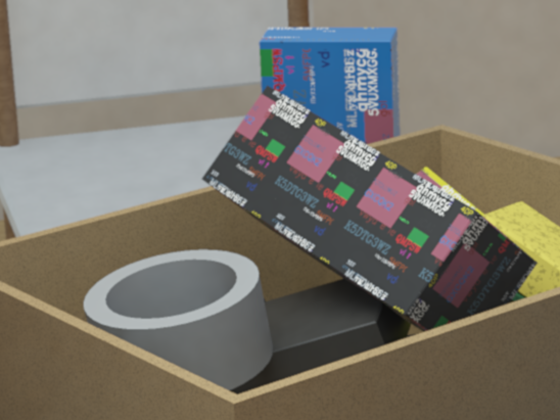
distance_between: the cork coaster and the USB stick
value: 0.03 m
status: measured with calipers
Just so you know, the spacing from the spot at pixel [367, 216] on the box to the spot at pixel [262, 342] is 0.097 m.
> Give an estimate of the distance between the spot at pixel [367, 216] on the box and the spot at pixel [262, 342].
0.097 m.
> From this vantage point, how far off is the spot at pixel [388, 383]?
1.179 m.
